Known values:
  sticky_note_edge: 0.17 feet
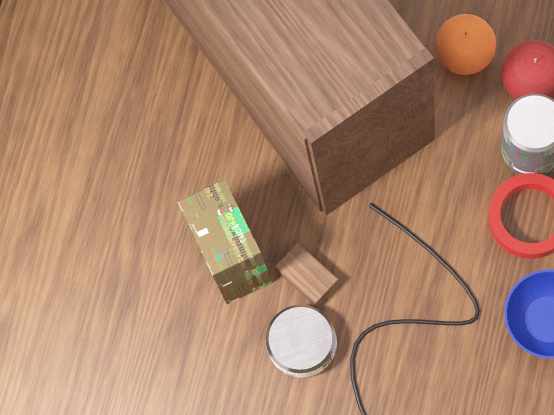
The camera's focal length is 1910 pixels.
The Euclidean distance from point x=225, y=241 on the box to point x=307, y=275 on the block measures 0.5 feet.
